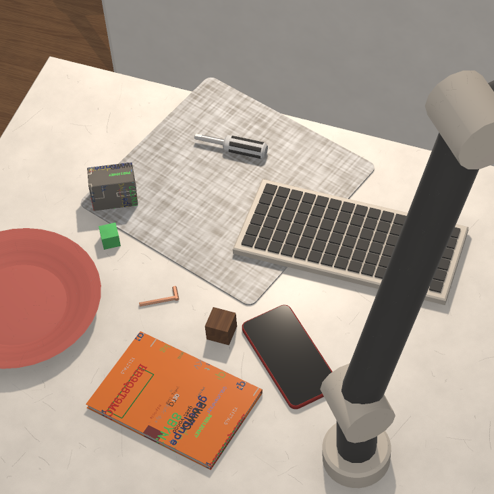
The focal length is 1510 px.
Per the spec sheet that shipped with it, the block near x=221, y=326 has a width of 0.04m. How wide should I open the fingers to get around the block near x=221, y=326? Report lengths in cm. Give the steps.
True size = 4.0 cm (as stated)
There's nothing to calculate: the width is 4.0 cm.
